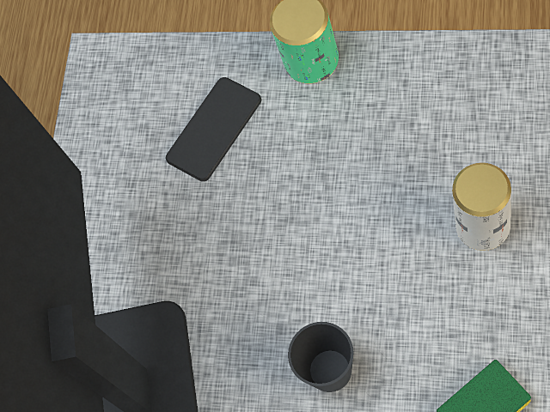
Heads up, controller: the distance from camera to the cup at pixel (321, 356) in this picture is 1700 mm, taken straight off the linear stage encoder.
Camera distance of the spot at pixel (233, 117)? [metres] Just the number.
1.87
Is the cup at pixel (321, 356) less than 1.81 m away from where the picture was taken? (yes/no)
Yes.
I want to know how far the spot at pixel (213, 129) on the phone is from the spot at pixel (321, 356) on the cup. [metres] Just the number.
0.42
